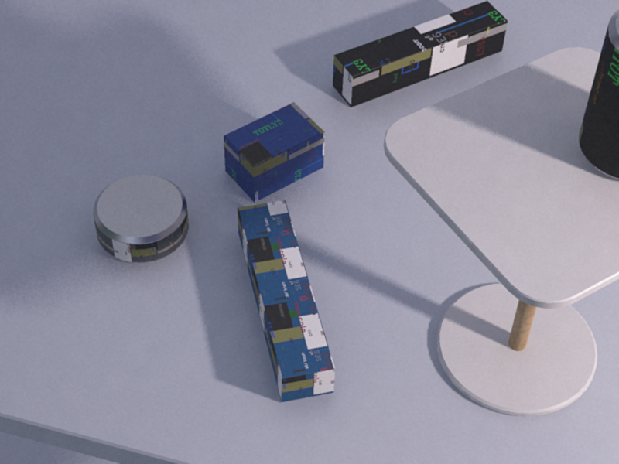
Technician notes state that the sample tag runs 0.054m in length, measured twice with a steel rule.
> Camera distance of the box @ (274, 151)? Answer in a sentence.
That's 1.1m.
